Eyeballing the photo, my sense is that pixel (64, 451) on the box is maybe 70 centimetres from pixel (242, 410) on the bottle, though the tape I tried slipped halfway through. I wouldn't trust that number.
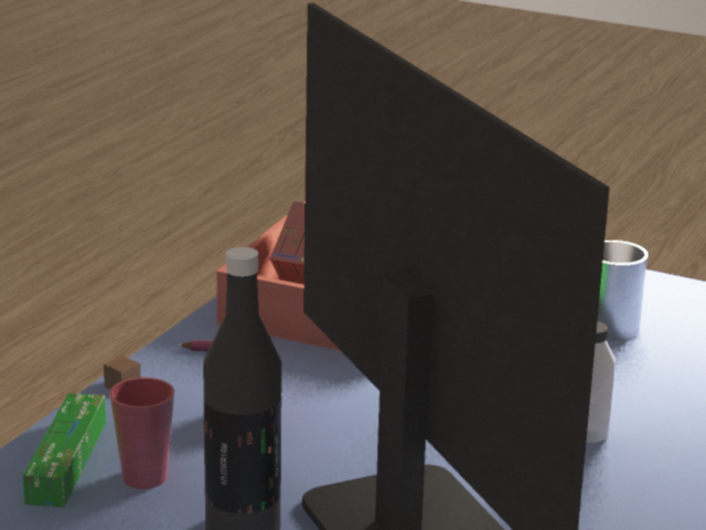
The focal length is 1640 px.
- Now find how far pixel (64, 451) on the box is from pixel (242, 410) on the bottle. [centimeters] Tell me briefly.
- Pixel (242, 410) on the bottle and pixel (64, 451) on the box are 26 centimetres apart.
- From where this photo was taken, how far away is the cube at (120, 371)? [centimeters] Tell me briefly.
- The range from the camera to the cube at (120, 371) is 190 centimetres.
